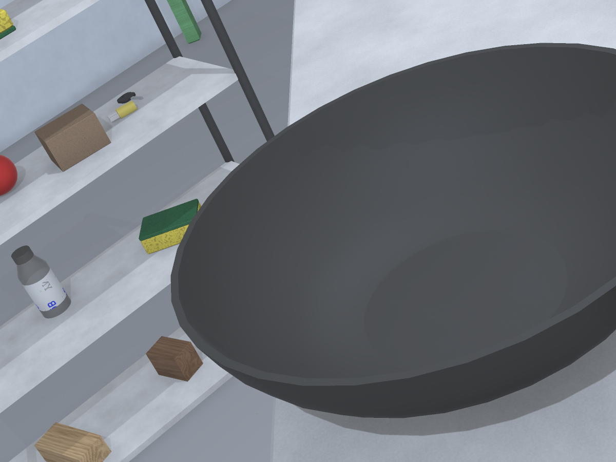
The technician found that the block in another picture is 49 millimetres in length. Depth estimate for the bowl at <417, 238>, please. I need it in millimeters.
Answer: 441 millimetres
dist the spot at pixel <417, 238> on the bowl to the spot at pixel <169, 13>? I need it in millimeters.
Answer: 2757 millimetres
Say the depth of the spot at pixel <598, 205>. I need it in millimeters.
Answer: 402 millimetres
